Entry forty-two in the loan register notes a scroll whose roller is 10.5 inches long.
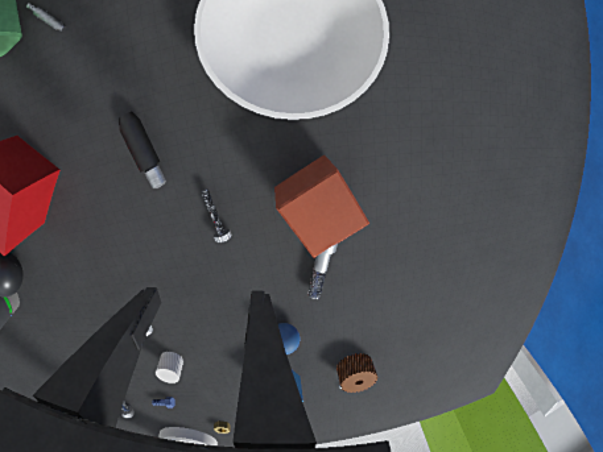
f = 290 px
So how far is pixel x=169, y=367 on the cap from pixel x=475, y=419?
About 45.3 inches apart.
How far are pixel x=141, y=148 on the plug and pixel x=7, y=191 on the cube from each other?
They're about 3.7 inches apart.
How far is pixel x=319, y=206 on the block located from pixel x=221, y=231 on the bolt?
About 2.9 inches, straight-line.
